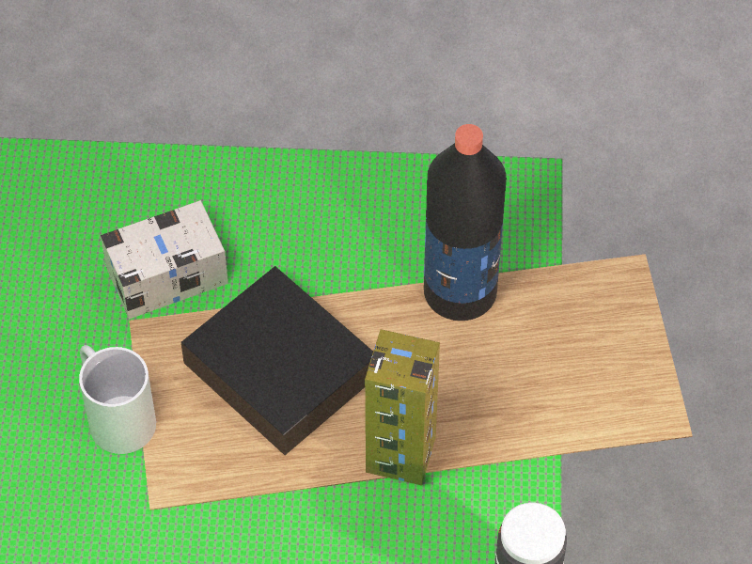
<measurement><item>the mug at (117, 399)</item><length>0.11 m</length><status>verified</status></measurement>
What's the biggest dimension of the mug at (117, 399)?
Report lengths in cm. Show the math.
Actual size = 11.0 cm (from the question)
There's nothing to calculate: the length is 11.0 cm.
